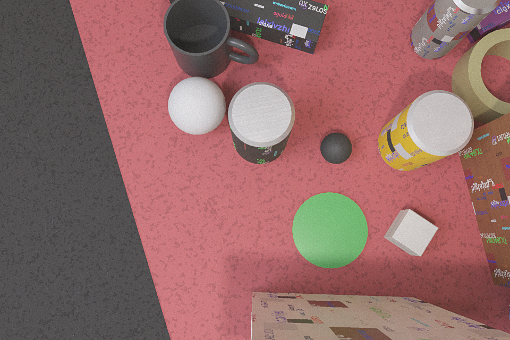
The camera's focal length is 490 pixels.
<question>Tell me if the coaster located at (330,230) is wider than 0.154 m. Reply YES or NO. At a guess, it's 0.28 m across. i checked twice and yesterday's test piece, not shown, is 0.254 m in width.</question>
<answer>NO.</answer>
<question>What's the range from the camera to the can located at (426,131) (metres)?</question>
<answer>0.48</answer>
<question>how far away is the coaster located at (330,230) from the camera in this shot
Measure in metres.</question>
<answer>0.585</answer>
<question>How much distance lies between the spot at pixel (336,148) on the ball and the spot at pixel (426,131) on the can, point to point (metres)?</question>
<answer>0.113</answer>
